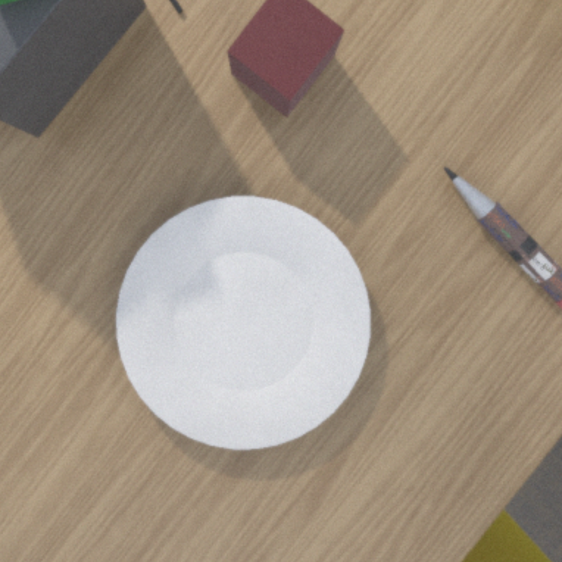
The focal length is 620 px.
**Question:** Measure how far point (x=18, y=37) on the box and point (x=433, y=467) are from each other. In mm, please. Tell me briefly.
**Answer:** Estimated: 344 mm.

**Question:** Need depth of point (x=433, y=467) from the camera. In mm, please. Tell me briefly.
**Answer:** 404 mm.

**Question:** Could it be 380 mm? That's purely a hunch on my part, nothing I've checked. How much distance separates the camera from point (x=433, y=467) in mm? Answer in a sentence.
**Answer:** It's about 404 mm away.

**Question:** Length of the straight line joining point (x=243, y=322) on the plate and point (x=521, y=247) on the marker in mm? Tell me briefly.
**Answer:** About 176 mm, straight-line.

